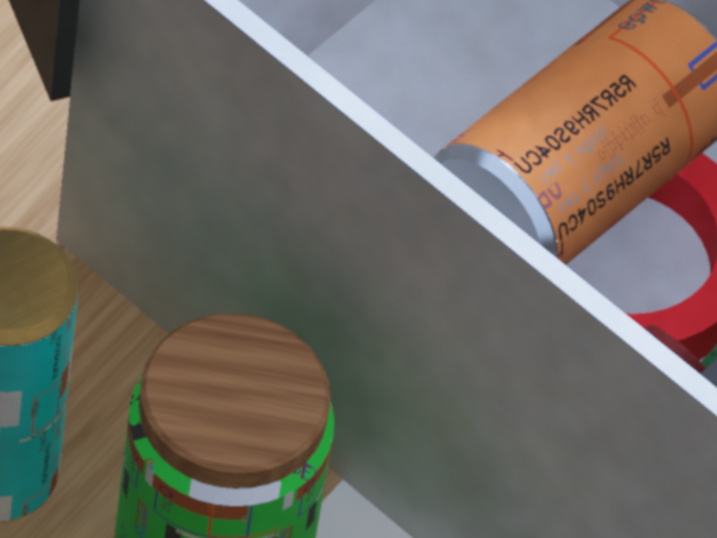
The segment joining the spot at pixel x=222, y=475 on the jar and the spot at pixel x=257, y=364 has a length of 5 cm.
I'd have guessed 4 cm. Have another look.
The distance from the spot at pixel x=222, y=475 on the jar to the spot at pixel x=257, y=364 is 5 cm.
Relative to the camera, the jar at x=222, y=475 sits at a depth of 234 cm.
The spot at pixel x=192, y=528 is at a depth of 237 cm.
